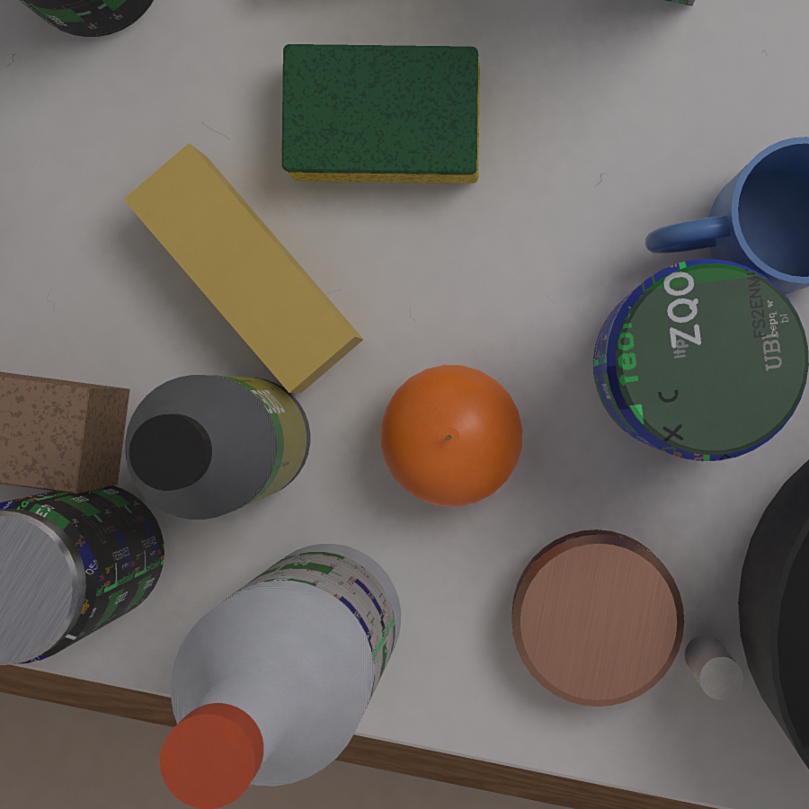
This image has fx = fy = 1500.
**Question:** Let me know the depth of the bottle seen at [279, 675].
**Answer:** Roughly 540 millimetres.

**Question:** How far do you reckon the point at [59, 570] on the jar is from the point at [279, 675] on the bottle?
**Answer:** Somewhere around 136 millimetres.

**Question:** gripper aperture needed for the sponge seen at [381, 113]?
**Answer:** 66 millimetres

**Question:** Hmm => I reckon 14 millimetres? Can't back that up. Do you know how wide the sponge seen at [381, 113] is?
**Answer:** I'd say 66 millimetres.

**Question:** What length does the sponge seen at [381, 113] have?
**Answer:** Around 95 millimetres long.

